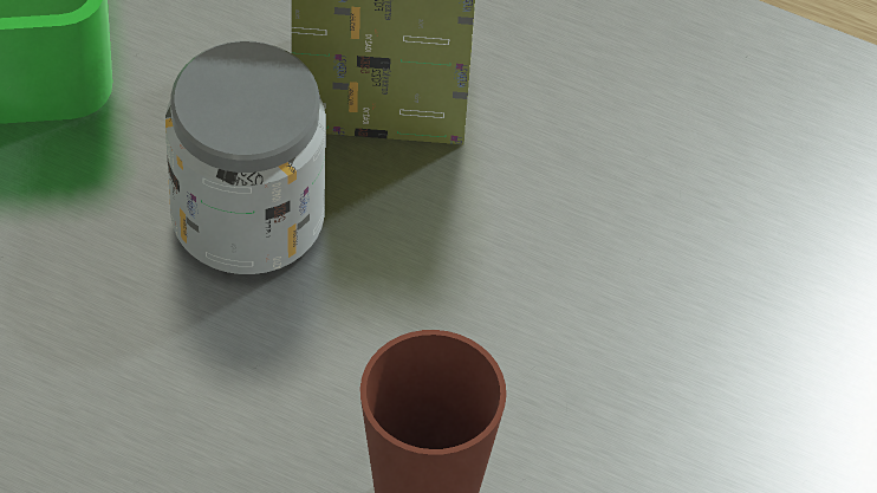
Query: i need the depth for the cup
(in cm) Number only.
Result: 159
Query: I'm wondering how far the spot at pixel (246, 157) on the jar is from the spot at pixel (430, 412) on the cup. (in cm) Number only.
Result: 16
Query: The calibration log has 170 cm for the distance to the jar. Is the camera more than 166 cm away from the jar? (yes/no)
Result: Yes
